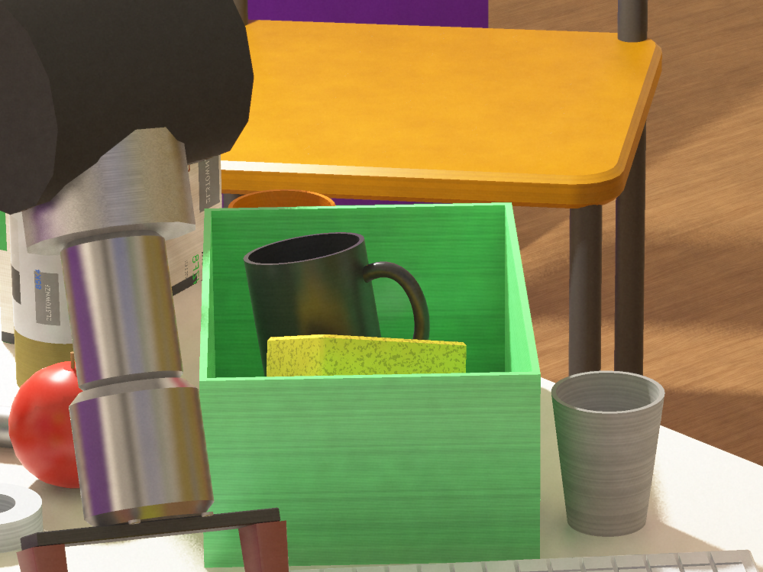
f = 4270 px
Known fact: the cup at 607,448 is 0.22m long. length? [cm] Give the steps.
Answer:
True span = 22.0 cm, as given
So the length is 22.0 cm.
